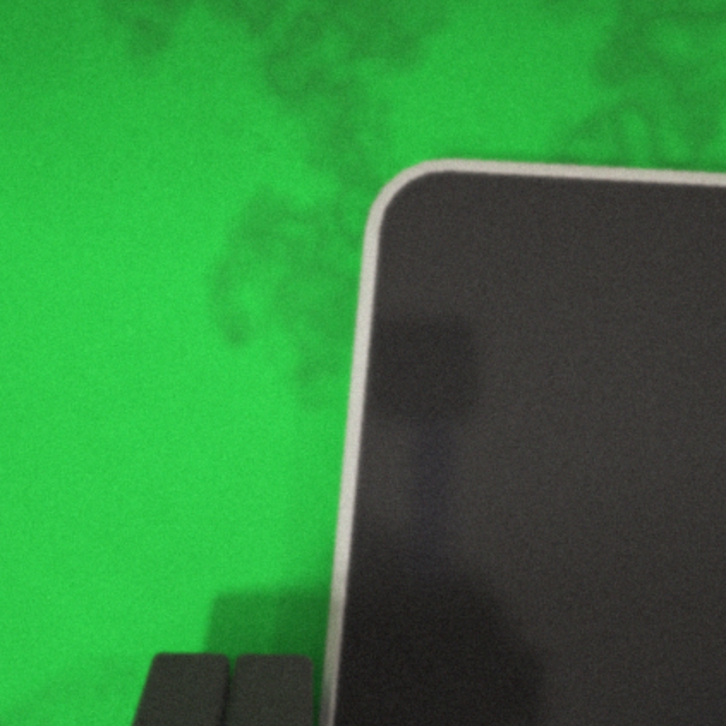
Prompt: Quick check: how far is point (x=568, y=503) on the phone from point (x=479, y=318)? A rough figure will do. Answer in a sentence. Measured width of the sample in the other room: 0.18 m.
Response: A string stretched from point (x=568, y=503) on the phone to point (x=479, y=318) would measure 0.03 m.

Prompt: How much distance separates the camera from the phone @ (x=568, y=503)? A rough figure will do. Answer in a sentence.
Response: The phone @ (x=568, y=503) is at a depth of 0.1 m.

